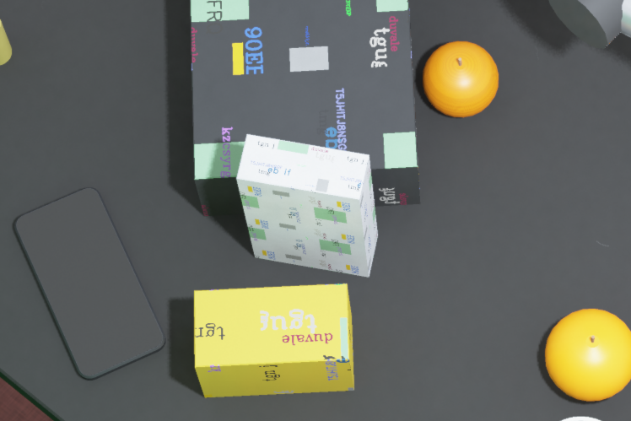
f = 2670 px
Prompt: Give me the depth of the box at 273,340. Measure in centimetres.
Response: 200 cm

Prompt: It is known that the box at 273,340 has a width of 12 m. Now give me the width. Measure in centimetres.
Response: I think there's been a mix-up: it looks like 12 cm, not 12 m.

